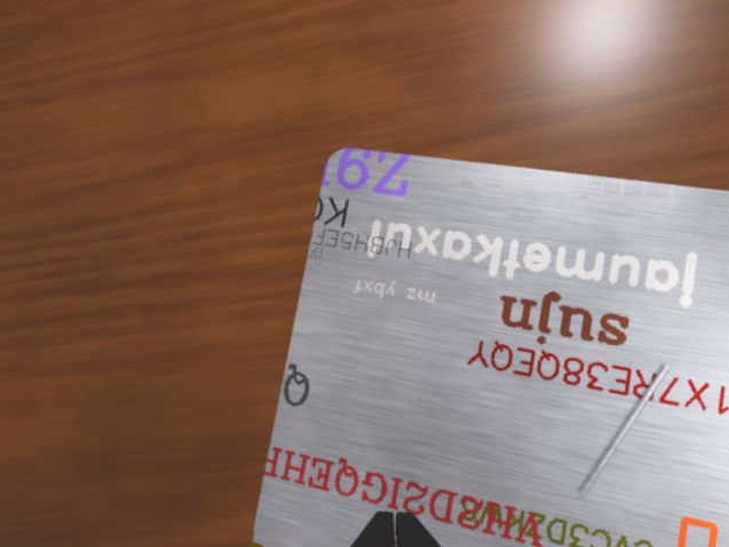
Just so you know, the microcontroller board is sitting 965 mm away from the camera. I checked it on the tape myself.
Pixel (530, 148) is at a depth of 334 mm.
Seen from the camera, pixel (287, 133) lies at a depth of 366 mm.
